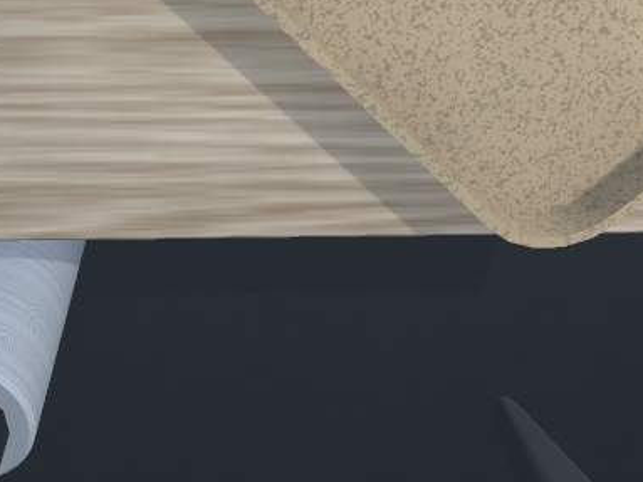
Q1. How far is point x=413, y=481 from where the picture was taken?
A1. Roughly 148.8 cm.

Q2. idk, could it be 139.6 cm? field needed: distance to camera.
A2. It's about 148.8 cm away.

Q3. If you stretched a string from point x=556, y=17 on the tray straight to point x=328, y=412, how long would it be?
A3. About 108.7 cm apart.

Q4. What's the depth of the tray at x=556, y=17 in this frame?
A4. Depth: 37.4 cm.

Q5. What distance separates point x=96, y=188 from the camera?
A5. Depth: 38.8 cm.

